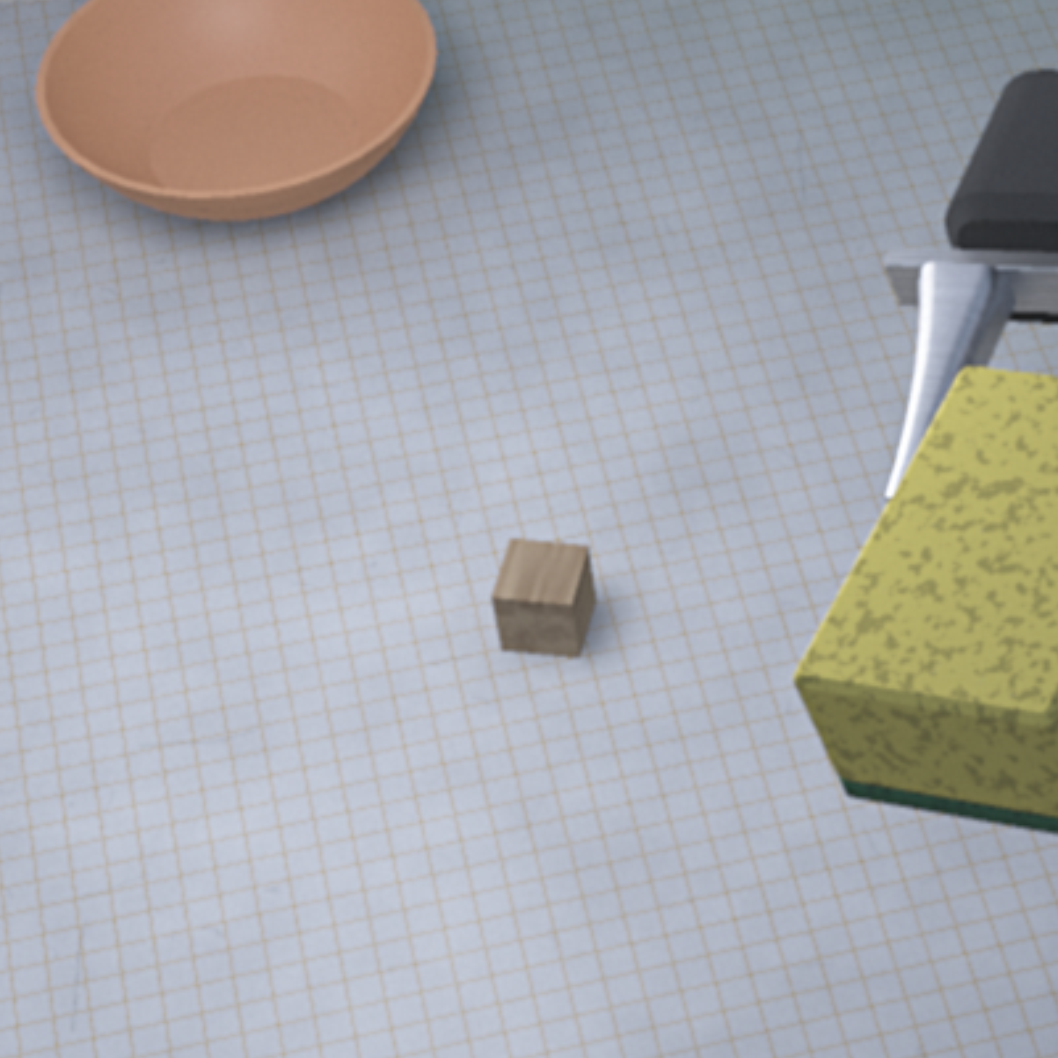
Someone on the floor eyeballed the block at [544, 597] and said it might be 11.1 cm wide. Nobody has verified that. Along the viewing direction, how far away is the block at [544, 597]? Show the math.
Real span: about 3.1 cm
Edge pixels: (494, 593), (594, 602)
Span in pixels = sqrt((594 - 494)^2 + (602 - 593)^2) = 100 px
Focal length: about 3270 px
Depth = focal length * real span / span in pixels = 3270 * 3.1 / 100 = 101.4 cm
